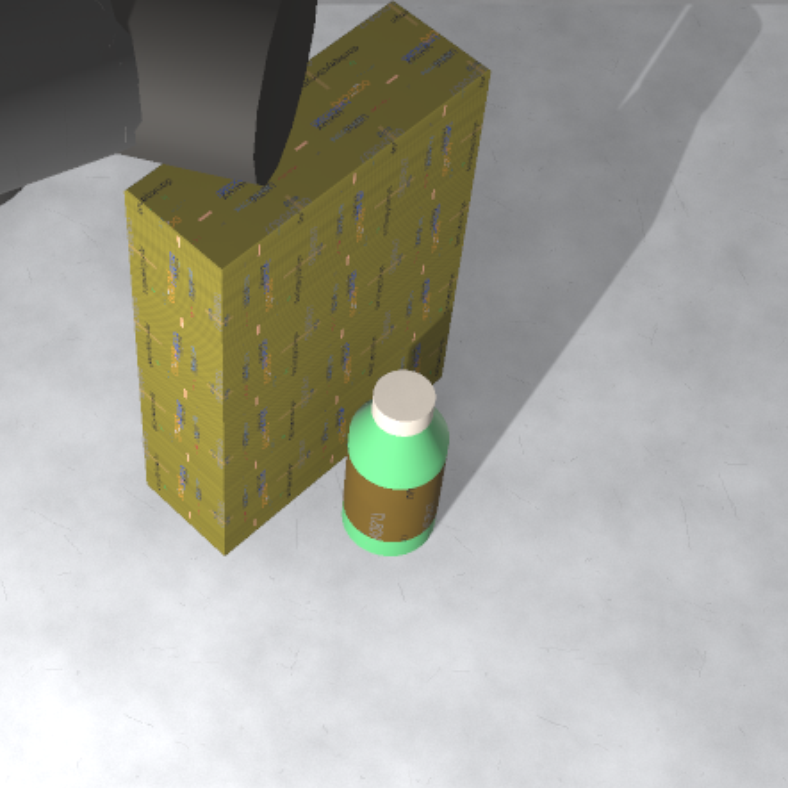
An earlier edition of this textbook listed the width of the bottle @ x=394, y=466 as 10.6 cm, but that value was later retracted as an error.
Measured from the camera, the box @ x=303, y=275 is 83.7 cm away.
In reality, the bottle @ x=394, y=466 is 4.8 cm wide.
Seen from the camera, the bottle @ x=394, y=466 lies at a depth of 91.4 cm.
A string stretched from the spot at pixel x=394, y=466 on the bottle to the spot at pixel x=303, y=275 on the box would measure 12.5 cm.
